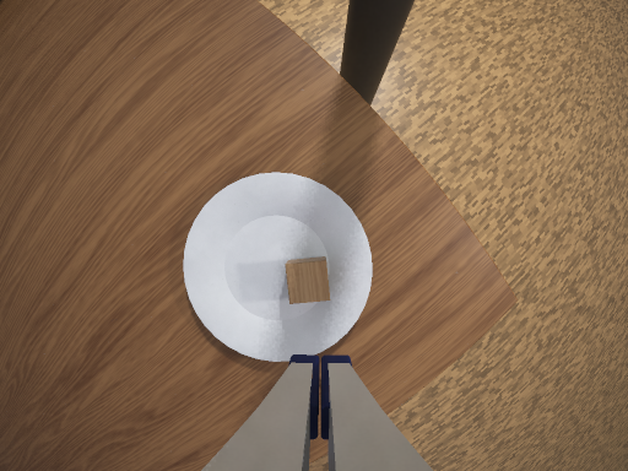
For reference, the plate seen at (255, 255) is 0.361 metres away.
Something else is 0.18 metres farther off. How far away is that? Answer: 0.541 metres
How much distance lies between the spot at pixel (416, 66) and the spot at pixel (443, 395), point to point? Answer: 1.818 metres
